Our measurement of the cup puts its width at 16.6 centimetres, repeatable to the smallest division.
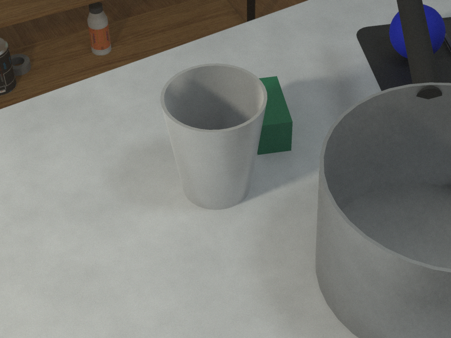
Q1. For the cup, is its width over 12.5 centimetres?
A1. yes

